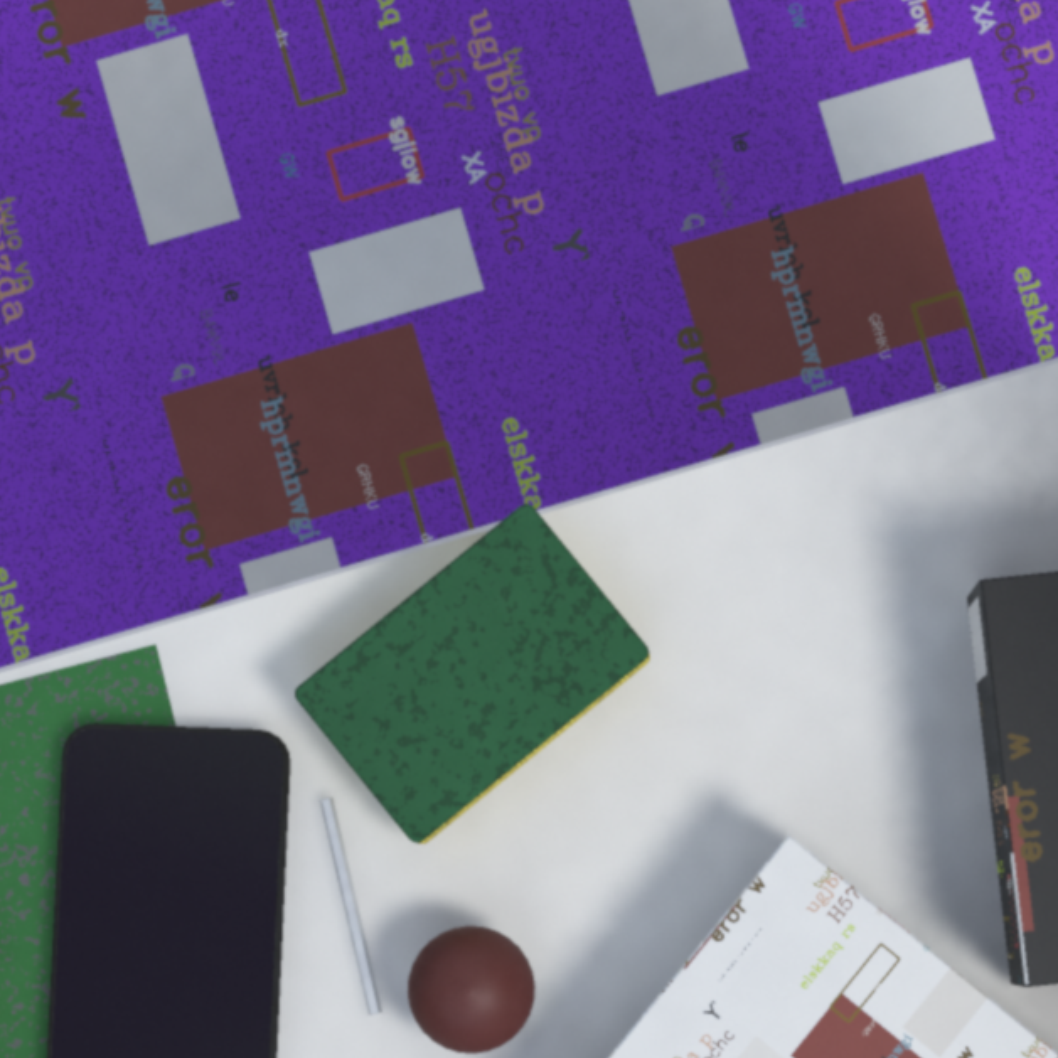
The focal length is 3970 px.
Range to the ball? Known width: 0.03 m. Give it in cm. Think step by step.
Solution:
True span = 3.0 cm (as stated)
Edges: (426, 944), (515, 1034)
Span in the image = sqrt((515 - 426)^2 + (1034 - 944)^2) = 127 px
Distance = focal length * true span / span in the image = 3970 * 3.0 / 127 = 93.8 cm
